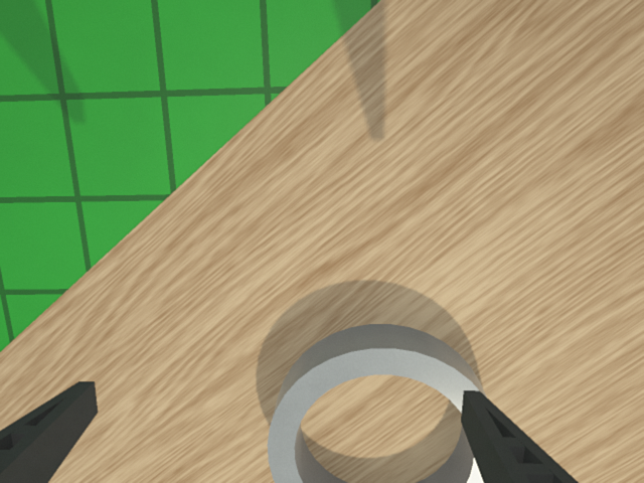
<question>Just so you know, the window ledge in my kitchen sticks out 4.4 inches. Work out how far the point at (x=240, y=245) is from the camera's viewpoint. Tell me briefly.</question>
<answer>Maybe 8.6 inches.</answer>
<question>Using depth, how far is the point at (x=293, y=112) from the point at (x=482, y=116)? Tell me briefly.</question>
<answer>Straight line: 3 inches.</answer>
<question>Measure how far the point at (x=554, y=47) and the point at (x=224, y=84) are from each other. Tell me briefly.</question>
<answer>About 5.1 inches.</answer>
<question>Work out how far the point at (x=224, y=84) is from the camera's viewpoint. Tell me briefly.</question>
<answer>7.9 inches from the camera.</answer>
